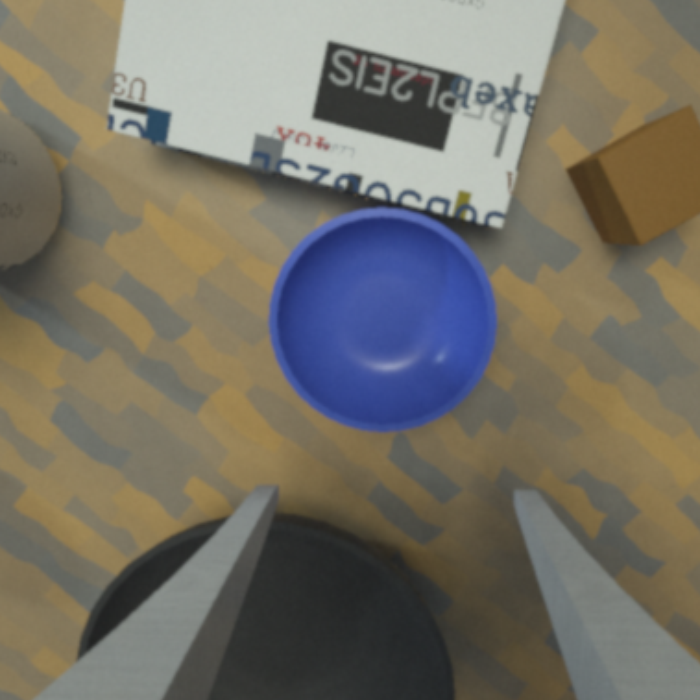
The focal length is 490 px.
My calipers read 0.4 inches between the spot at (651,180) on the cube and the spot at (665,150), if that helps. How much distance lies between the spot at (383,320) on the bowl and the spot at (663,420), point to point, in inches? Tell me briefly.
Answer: 5 inches
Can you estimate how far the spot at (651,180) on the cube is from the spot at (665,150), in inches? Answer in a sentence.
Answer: You said it's 0.4 inches.
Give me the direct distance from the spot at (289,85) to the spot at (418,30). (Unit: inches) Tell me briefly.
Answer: Straight line: 1.8 inches.
